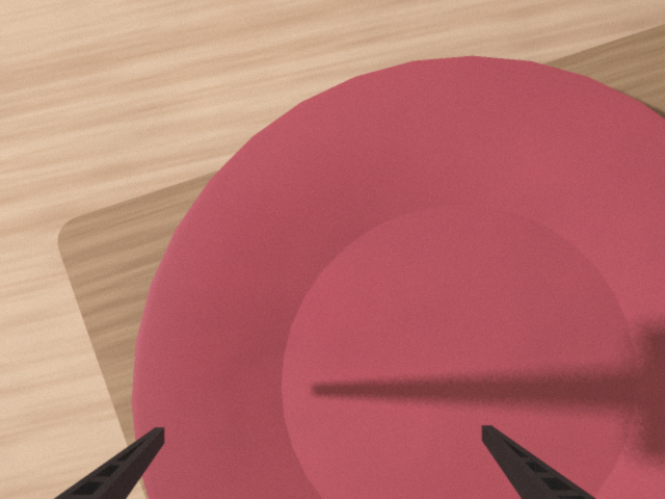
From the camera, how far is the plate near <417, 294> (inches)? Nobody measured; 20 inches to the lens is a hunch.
approximately 6.9 inches

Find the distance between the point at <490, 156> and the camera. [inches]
approximately 6.6 inches

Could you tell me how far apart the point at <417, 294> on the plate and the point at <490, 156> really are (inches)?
approximately 2.4 inches

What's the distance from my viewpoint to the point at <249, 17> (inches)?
approximately 6.9 inches

